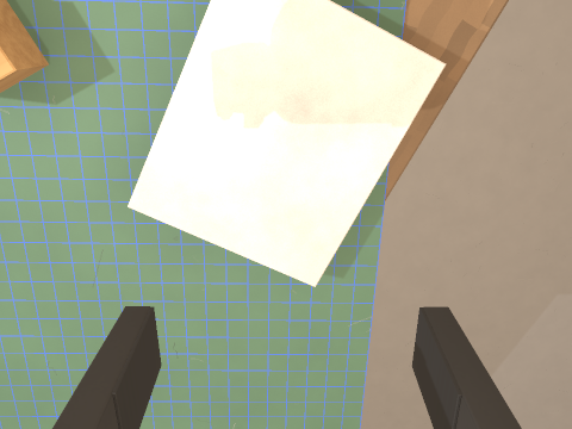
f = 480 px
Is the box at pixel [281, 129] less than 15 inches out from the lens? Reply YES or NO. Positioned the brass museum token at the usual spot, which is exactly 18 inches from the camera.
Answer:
YES.
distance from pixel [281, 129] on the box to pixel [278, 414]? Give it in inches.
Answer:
9.2 inches.
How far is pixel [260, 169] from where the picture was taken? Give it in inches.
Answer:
11.4 inches.
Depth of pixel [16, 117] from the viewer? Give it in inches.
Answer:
11.5 inches.
